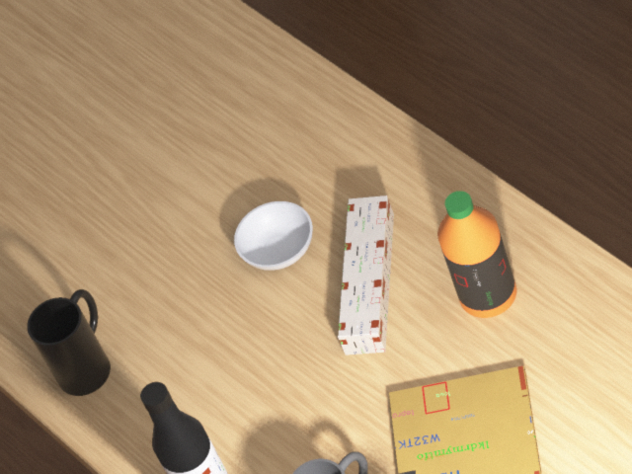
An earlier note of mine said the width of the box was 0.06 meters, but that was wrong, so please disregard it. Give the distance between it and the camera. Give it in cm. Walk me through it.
Real size ≈ 5.5 cm
Edge pixels: (342, 273), (389, 276)
Apparent size = sqrt((389 - 342)^2 + (276 - 273)^2) = 47 px
Focal length ≈ 2490 px
Distance from the camera = focal length * real size / apparent size = 2490 * 5.5 / 47 = 291.4 cm
